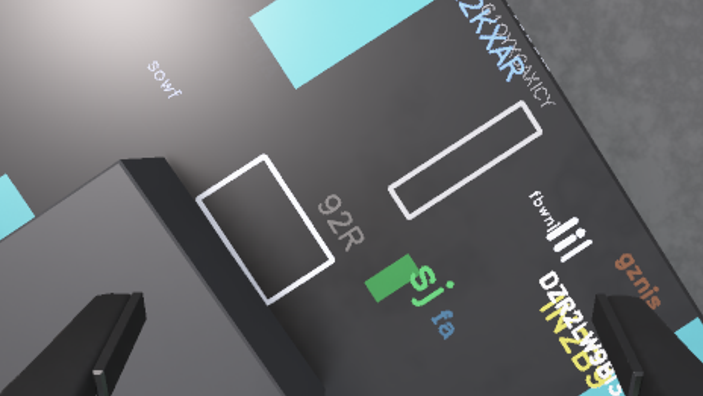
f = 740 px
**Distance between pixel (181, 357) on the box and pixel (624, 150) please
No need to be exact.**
roughly 0.86 metres

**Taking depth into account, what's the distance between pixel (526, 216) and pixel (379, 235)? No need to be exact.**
roughly 0.05 metres

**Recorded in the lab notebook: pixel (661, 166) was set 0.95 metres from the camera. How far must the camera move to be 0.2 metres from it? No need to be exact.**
0.75 metres

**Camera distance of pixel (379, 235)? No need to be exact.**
roughly 0.27 metres

